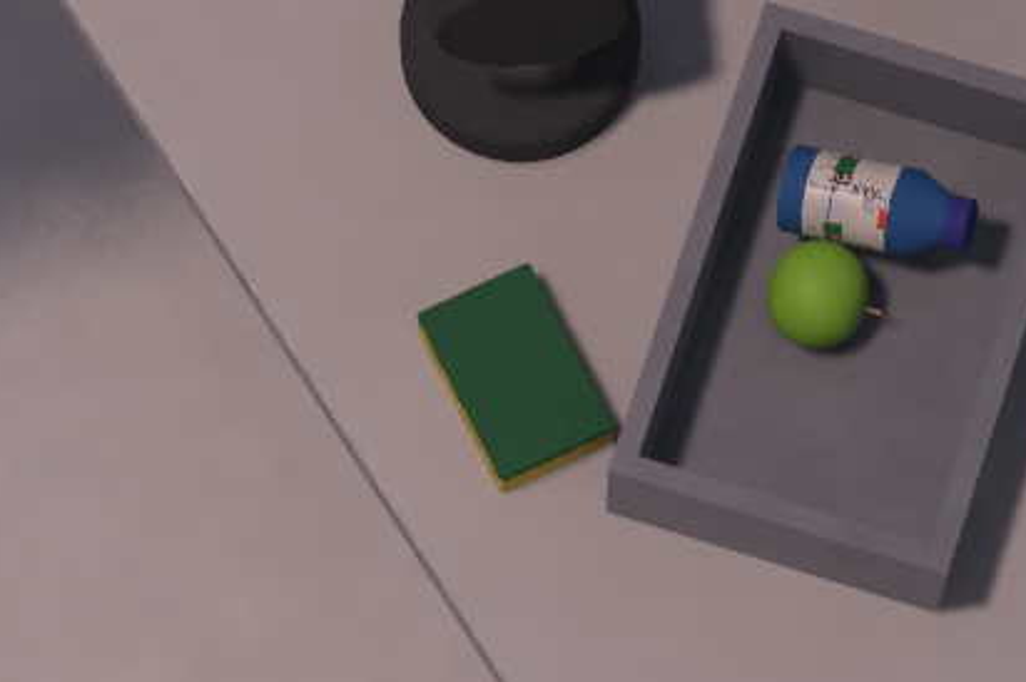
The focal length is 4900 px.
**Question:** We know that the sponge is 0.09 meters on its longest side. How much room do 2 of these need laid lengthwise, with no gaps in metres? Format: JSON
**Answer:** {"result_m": 0.18}

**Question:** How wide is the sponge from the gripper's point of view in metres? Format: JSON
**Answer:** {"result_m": 0.06}

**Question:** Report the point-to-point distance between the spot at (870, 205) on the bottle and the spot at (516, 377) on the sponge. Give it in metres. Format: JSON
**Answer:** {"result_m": 0.17}

